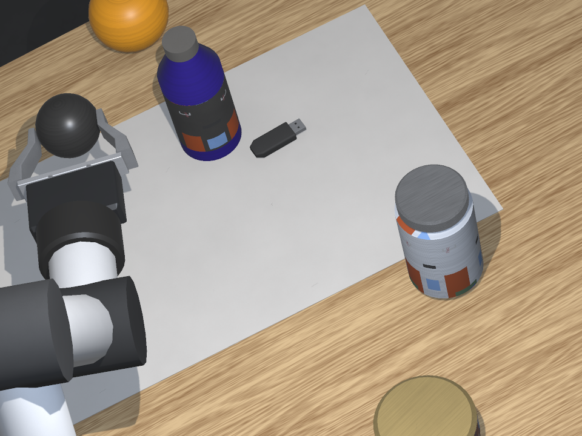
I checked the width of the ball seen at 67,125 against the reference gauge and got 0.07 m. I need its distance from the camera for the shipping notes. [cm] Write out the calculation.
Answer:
Physical size ≈ 7.0 cm (as stated)
Edge pixels: (36, 131), (96, 120)
Size in pixels = √((96 - 36)² + (131 - 120)²) = 61 px
Focal length ≈ 2250 px
Distance = focal length · physical size / size in pixels = 2250 · 7.0 / 61 = 258.2 cm
